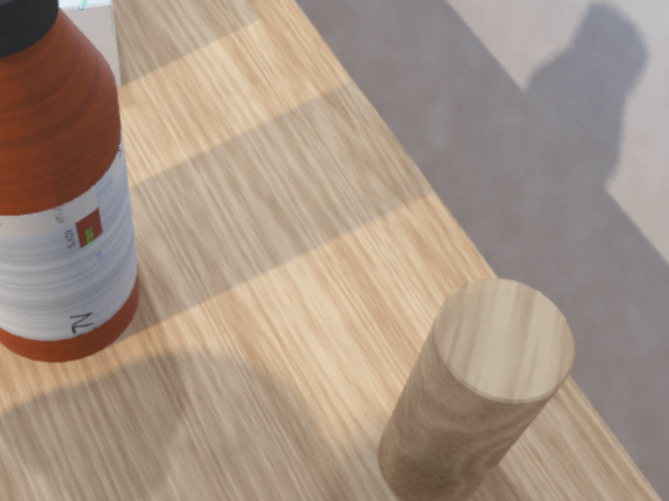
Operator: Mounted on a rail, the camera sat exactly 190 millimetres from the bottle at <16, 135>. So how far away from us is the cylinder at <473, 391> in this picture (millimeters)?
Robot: The camera is 196 millimetres from the cylinder at <473, 391>.
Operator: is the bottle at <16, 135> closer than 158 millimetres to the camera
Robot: no
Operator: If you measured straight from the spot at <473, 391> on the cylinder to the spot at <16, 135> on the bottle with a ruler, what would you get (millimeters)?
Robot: I get 111 millimetres.
